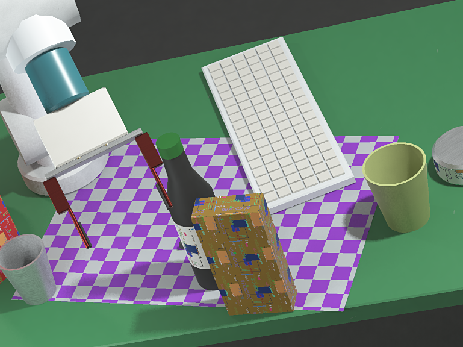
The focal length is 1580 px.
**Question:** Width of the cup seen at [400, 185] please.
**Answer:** 0.07 meters

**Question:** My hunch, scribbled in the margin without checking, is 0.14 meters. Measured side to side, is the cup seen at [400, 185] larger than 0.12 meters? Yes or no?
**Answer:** no

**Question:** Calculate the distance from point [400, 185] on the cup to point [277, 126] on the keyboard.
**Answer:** 0.32 meters

